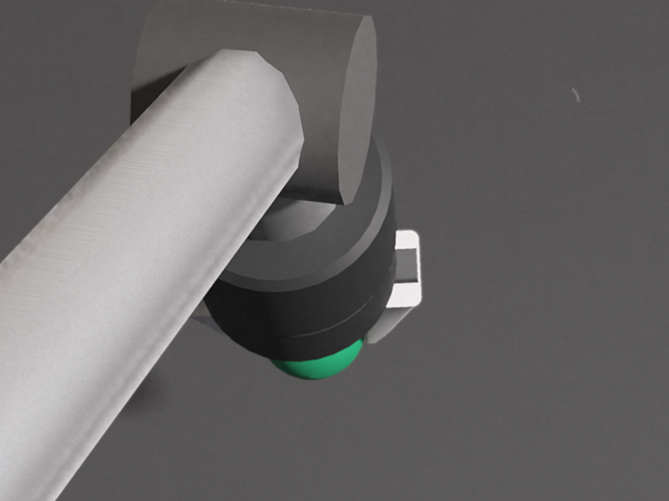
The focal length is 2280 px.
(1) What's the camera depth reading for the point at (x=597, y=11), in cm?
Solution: 135.3 centimeters
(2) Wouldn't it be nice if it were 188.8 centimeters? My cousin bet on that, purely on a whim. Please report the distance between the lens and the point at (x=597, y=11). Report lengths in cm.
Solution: 135.3 centimeters
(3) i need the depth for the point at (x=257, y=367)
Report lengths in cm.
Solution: 103.3 centimeters
